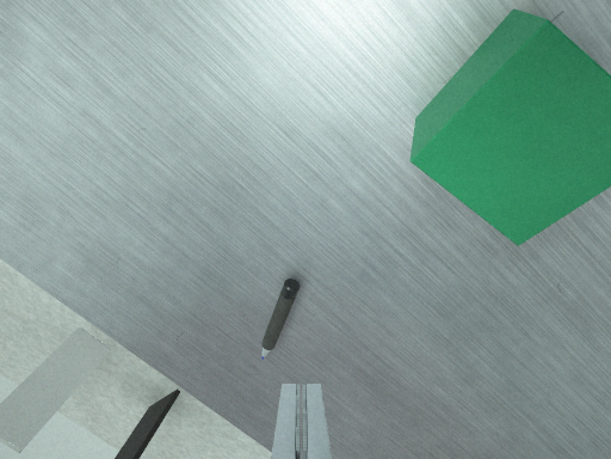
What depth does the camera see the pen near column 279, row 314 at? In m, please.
0.231
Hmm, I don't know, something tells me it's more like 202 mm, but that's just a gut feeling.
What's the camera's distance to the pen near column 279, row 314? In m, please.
0.231
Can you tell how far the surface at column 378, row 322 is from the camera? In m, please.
0.223
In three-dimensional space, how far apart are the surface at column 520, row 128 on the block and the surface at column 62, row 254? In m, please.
0.322
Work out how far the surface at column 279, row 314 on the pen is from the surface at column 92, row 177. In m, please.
0.15
